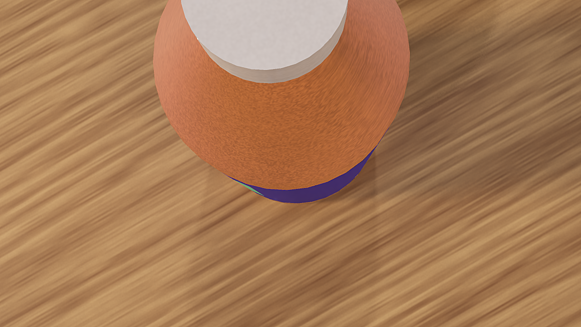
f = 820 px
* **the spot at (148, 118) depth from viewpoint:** 34cm.
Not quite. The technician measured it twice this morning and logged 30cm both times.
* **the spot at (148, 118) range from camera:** 30cm.
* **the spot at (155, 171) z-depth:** 30cm.
